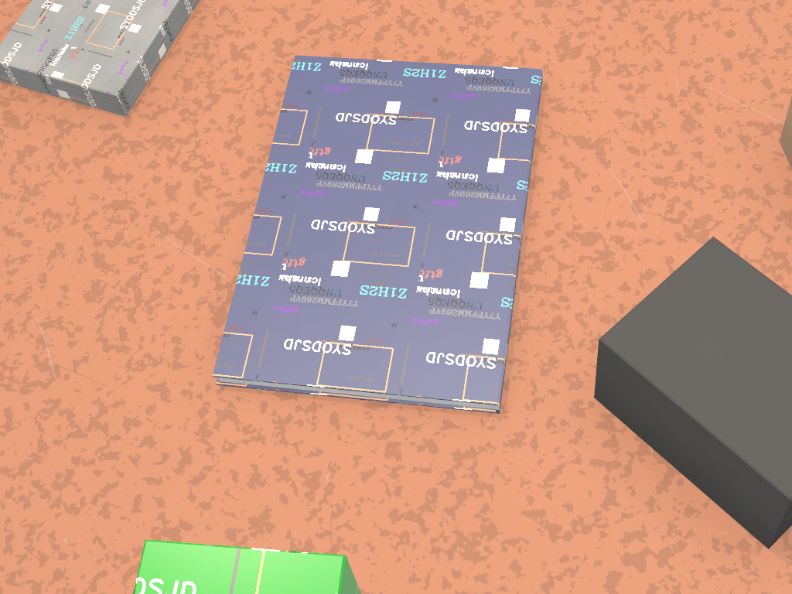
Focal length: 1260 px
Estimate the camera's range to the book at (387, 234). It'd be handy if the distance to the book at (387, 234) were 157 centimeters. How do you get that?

Actual span ≈ 15.7 cm
Endpoints: (255, 211), (521, 245)
Apparent span = √((521 - 255)² + (245 - 211)²) = 268 px
Distance from the camera = focal length · actual span / apparent span = 1260 · 15.7 / 268 = 73.8 cm
